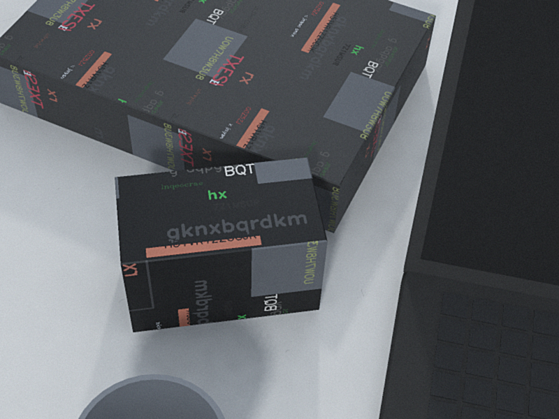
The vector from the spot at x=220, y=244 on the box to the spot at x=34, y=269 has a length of 14.8 centimetres.
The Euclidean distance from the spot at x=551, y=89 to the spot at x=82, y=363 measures 32.3 centimetres.
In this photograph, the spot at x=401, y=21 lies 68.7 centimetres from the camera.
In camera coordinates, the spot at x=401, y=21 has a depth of 68.7 centimetres.
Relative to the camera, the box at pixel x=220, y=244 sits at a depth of 52.9 centimetres.
